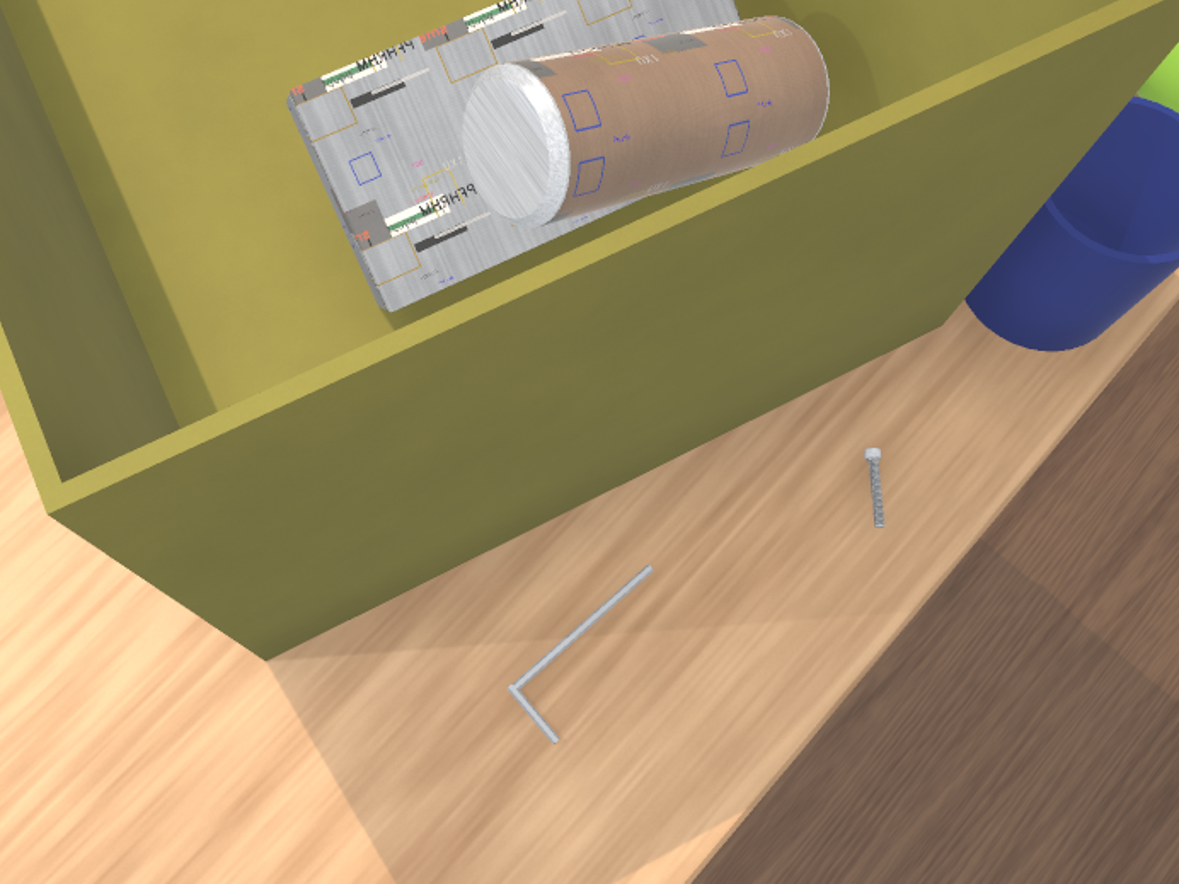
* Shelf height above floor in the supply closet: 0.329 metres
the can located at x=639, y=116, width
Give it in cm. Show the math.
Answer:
Depth ≈ 40.0 cm
Endpoints: (631, 41), (661, 191)
Size in pixels = sqrt((661 - 631)^2 + (191 - 41)^2) = 153 px
Focal length ≈ 1200 px
Real size = depth * size in pixels / focal length = 40.0 * 153 / 1200 = 5.1 cm
